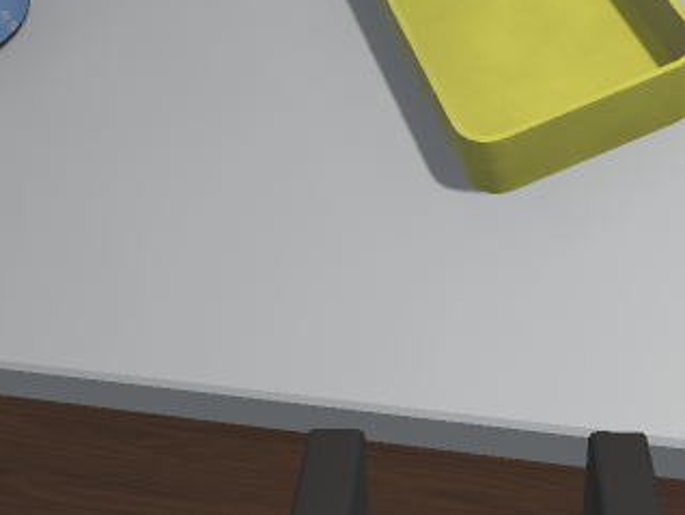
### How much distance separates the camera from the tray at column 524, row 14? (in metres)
Around 0.362 m

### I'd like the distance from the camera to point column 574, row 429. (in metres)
Around 0.279 m

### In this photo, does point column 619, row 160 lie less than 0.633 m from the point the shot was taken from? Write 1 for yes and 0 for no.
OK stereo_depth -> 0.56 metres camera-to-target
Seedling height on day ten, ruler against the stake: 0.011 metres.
1

